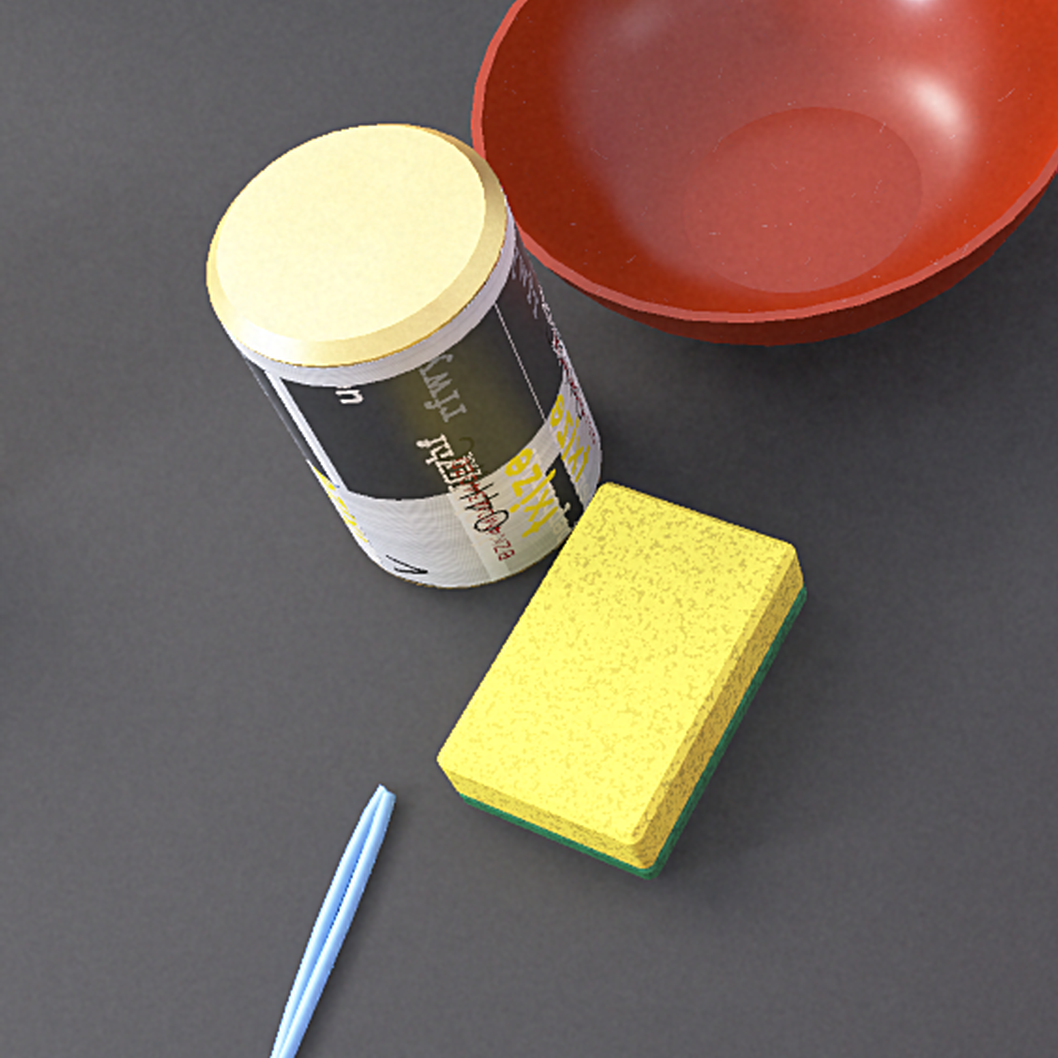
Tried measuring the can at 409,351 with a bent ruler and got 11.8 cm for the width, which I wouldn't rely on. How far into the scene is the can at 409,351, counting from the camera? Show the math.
Actual size ~ 7.1 cm
Endpoints: (284, 422), (542, 293)
Size in pixels = sqrt((542 - 284)**2 + (422 - 293)**2) = 288 px
Focal length ~ 2010 px
Depth = focal length * actual size / size in pixels = 2010 * 7.1 / 288 = 49.6 cm
